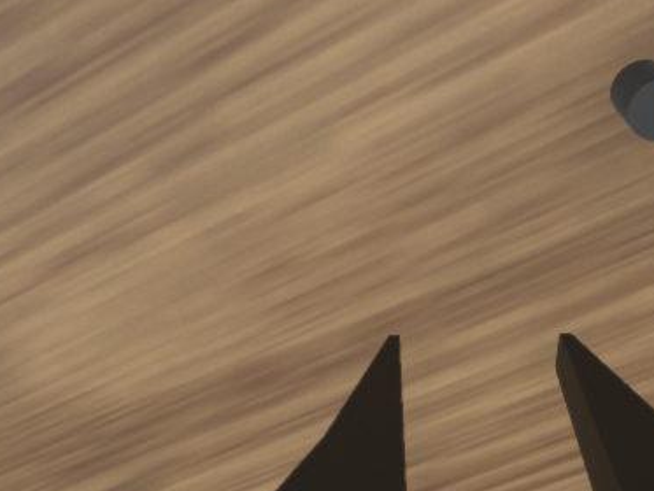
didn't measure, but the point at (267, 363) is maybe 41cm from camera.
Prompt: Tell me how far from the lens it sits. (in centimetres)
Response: 26.1 centimeters.

